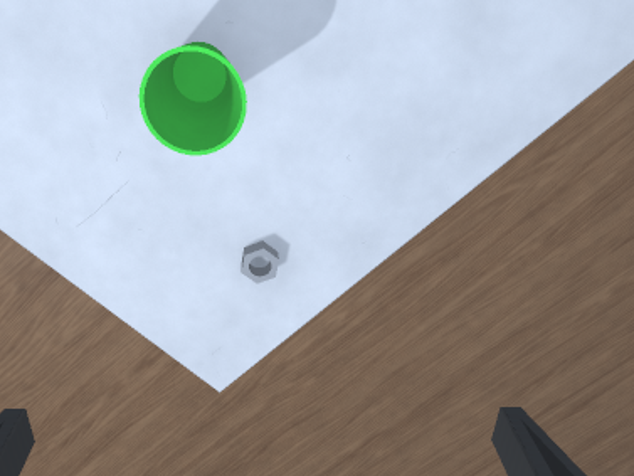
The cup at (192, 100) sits 47 cm from the camera.
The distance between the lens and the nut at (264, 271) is 54 cm.
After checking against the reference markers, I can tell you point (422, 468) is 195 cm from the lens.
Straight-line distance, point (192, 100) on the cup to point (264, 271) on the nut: 17 cm.
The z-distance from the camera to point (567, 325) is 176 cm.
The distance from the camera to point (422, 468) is 195 cm.
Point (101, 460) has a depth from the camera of 175 cm.
